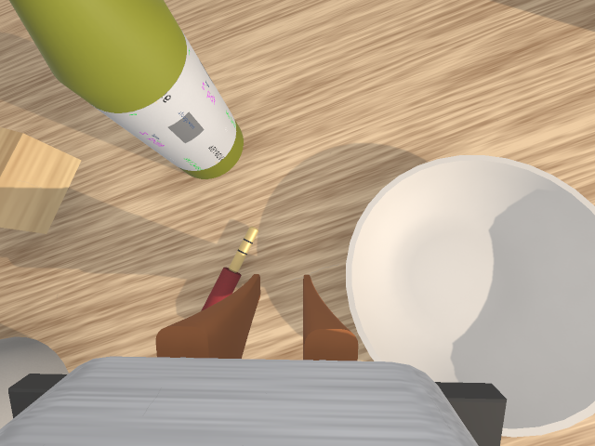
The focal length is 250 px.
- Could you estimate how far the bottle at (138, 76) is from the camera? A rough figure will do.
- 9 centimetres
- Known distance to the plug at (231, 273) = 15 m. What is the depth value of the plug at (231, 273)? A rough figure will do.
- About 15 centimetres, going by the photo. Is 15 m a typo?
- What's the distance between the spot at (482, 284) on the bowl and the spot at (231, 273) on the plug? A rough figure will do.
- 14 centimetres
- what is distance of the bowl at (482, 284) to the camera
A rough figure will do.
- 14 centimetres
